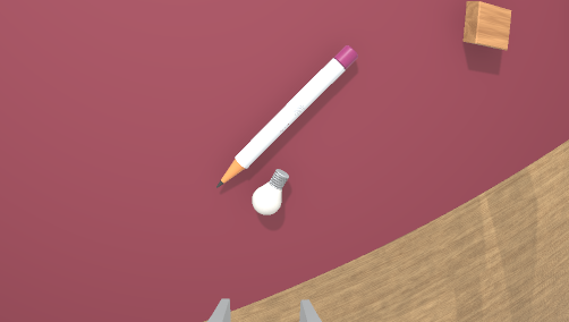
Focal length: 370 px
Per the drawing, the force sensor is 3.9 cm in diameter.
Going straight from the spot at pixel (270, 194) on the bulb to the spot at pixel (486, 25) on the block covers 22.4 cm.
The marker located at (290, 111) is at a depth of 26.6 cm.
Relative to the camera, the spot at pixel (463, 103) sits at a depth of 29.8 cm.
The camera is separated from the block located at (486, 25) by 25.4 cm.
